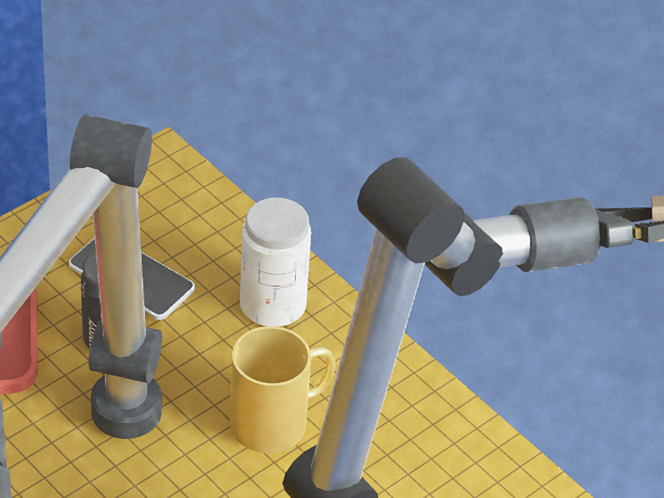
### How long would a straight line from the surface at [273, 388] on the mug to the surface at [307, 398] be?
approximately 0.08 m

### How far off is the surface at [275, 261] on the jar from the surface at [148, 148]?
approximately 0.38 m

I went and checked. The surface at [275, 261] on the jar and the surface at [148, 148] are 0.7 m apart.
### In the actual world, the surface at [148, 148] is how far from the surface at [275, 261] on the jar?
0.7 m

